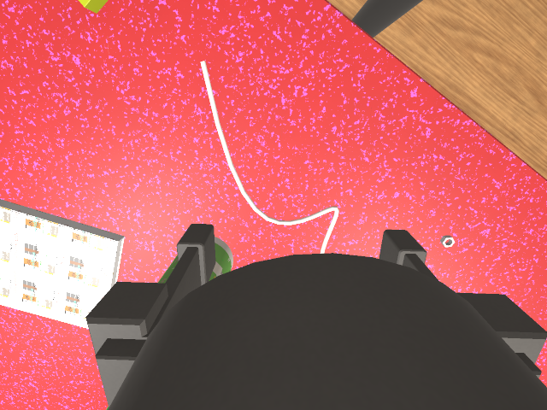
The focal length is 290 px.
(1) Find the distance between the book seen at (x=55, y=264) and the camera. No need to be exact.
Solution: 0.37 m
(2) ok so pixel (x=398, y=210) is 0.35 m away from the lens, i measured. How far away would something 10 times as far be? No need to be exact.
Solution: 3.5 m
